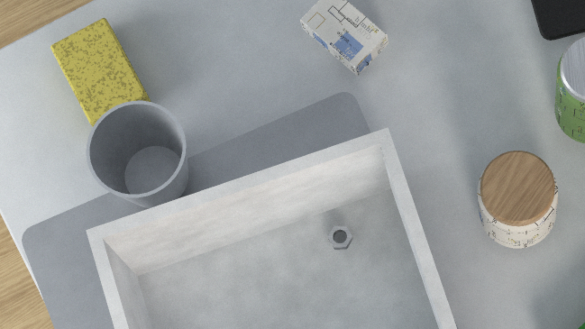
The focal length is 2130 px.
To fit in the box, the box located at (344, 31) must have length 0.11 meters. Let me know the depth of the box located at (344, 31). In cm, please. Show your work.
Physical span ≈ 7.4 cm
Opposite edges: (314, 5), (374, 57)
Span in pixels = √((374 − 314)² + (57 − 5)²) = 79 px
Depth = focal length × physical span ÷ span in pixels = 2130 × 7.4 ÷ 79 = 199.5 cm
